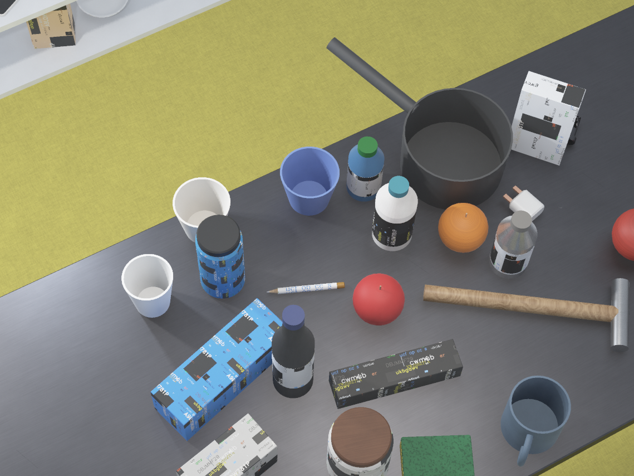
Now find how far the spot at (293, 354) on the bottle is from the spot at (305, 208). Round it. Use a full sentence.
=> In the real scene, the spot at (293, 354) on the bottle and the spot at (305, 208) are separated by 0.3 m, point to point.
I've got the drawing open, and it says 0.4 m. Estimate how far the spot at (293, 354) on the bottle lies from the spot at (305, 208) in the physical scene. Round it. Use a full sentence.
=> A string stretched from the spot at (293, 354) on the bottle to the spot at (305, 208) would measure 0.4 m.
